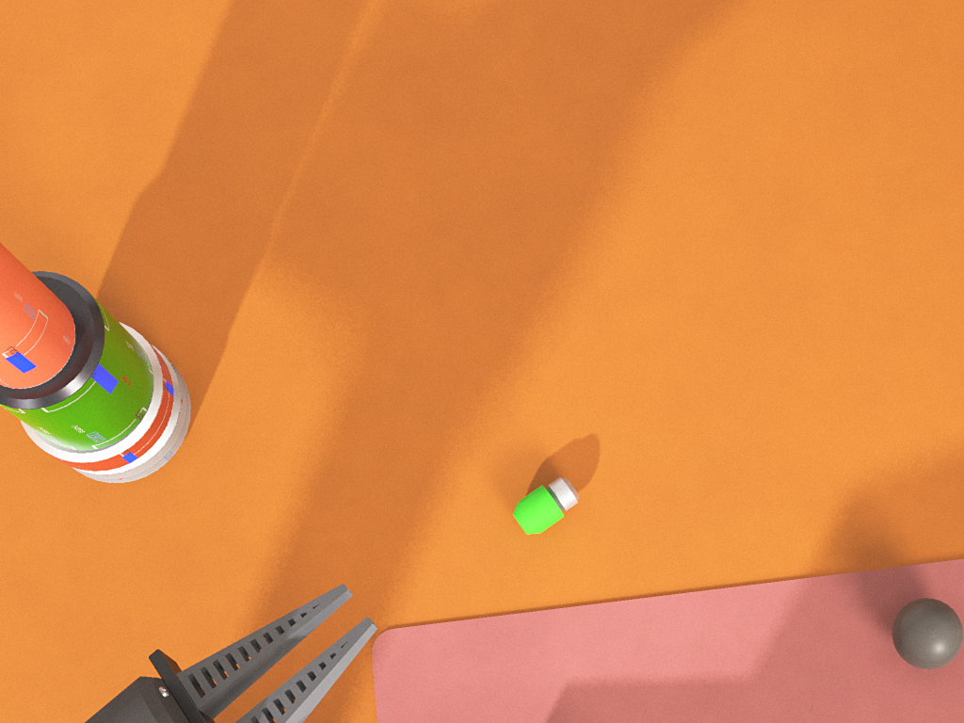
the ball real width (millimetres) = 39
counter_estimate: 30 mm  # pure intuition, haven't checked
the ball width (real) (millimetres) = 39
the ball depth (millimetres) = 1054
